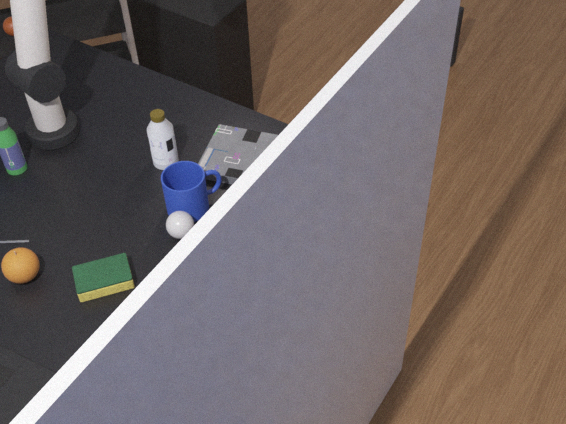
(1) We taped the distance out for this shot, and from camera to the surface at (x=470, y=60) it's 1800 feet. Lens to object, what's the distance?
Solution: That 1800 feet doesn't fit this picture. I'd estimate 10.7 feet.
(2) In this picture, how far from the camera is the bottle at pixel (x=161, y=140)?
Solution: Roughly 5.5 feet.
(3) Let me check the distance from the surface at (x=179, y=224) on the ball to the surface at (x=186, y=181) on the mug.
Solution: Roughly 0.4 feet.
